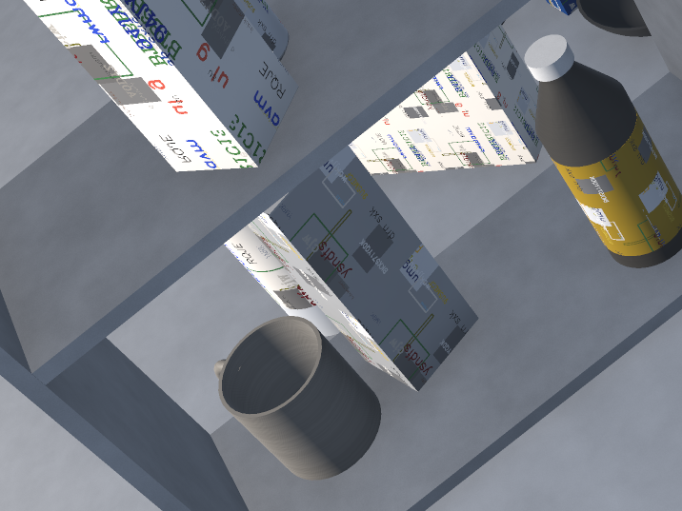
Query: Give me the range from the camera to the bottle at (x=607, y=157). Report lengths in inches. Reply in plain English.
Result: The bottle at (x=607, y=157) is at a depth of 37.4 in.
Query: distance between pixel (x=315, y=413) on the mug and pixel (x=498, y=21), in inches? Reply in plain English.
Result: Measured in 3D, the distance from pixel (x=315, y=413) on the mug to pixel (x=498, y=21) is 13.3 in.
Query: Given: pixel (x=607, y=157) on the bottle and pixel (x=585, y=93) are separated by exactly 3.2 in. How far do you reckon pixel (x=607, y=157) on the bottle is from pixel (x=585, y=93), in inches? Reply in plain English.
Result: The Euclidean distance from pixel (x=607, y=157) on the bottle to pixel (x=585, y=93) measures 3.2 in.
